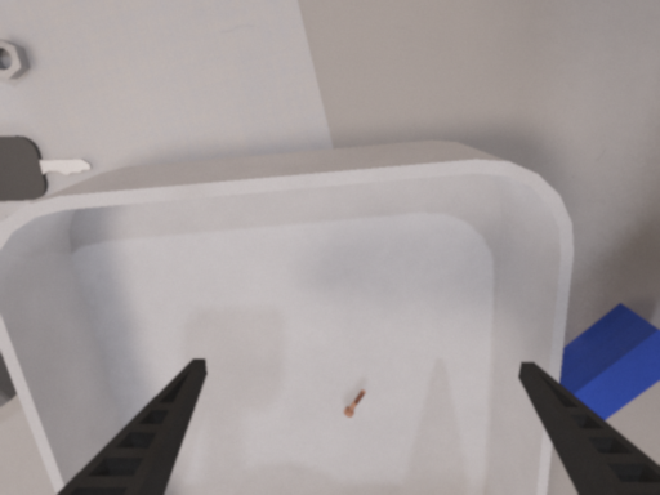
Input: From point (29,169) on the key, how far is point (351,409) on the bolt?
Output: 18.9cm
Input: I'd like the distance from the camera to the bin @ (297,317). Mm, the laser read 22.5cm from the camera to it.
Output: 22.5cm
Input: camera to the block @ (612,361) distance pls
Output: 21.5cm
